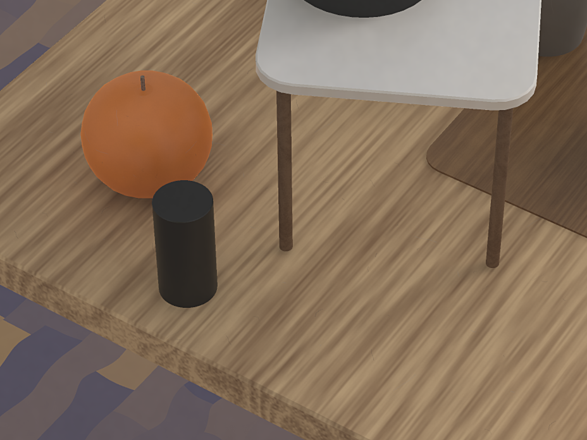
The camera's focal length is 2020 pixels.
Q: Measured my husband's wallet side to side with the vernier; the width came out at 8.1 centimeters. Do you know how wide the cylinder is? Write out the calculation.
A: Distance from the camera ≈ 115.9 cm
Opposite edges: (155, 245), (215, 242)
Apparent size = √((215 - 155)² + (245 - 242)²) = 60 px
Real size = distance from the camera · apparent size / focal length = 115.9 · 60 / 2020 = 3.4 cm
